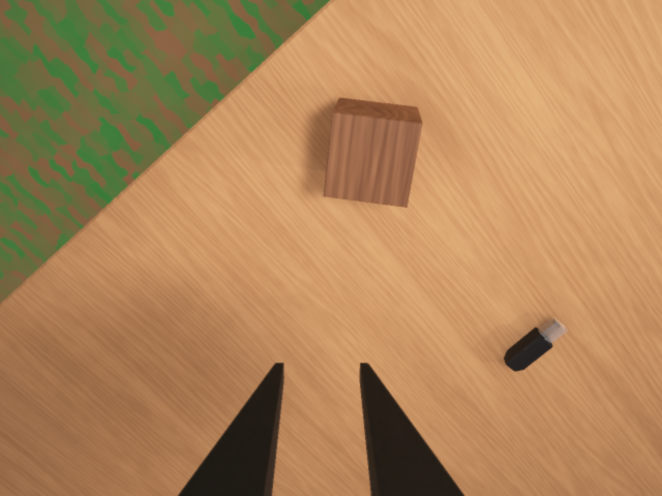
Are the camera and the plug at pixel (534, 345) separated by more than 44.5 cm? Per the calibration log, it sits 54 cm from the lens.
yes
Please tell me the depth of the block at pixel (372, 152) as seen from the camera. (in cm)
approximately 42 cm
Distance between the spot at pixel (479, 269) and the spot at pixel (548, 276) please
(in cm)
approximately 6.7 cm
